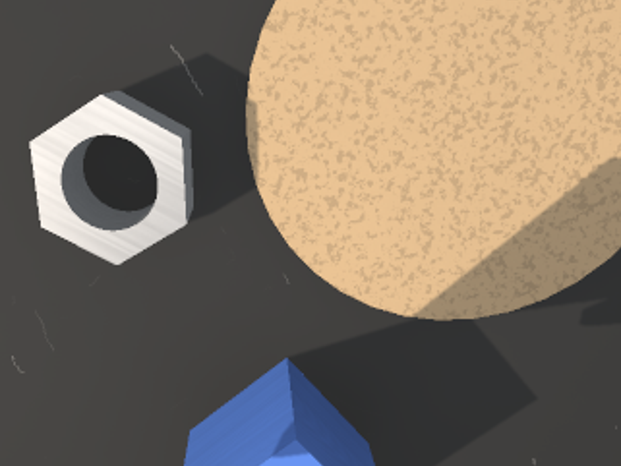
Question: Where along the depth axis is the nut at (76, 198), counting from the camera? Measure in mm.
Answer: The depth is 127 millimeters.

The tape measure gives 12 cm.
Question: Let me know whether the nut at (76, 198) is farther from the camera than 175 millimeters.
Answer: no

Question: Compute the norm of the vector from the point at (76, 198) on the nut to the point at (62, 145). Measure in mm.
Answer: 13 millimeters

